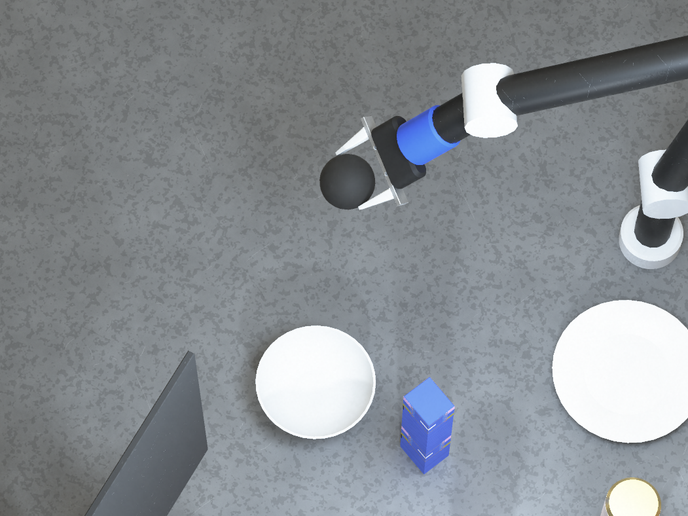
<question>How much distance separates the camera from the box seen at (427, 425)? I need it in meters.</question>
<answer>3.19 m</answer>
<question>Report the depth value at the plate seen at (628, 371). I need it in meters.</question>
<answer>3.41 m</answer>
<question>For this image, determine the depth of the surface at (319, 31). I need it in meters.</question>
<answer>3.59 m</answer>
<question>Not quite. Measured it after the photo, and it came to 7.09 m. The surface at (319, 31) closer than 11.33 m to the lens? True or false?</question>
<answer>True</answer>
